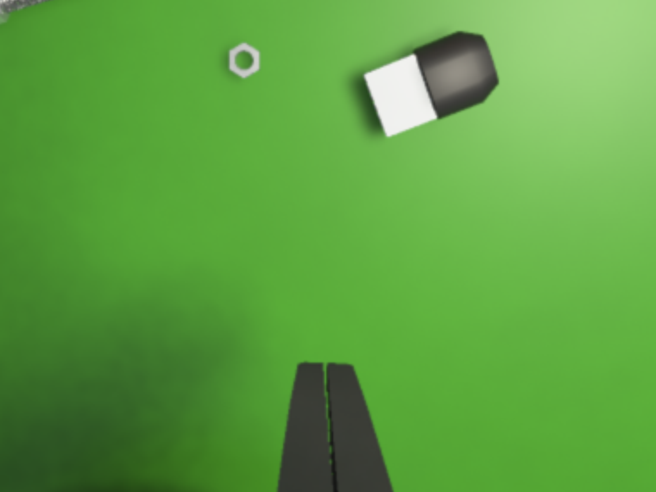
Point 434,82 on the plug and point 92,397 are 171 mm apart.
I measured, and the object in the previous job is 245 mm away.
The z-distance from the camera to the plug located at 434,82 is 218 mm.
